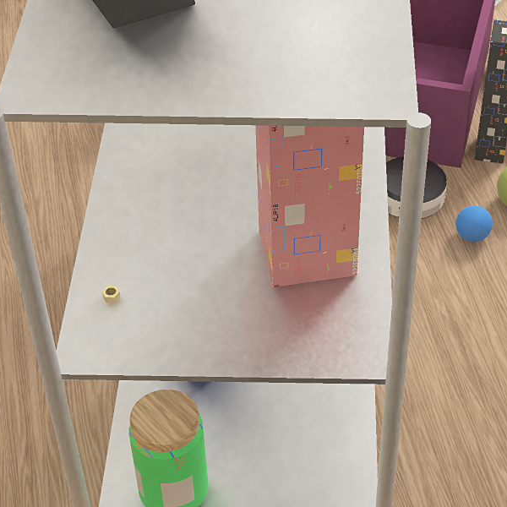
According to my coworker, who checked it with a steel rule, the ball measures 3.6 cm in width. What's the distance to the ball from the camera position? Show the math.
True size = 3.6 cm (given)
Edge pixels: (461, 236), (487, 210)
Size in pixels = sqrt((487 - 461)^2 + (236 - 210)^2) = 37 px
Focal length ≈ 1200 px
Distance = focal length * true size / size in pixels = 1200 * 3.6 / 37 = 116.8 cm
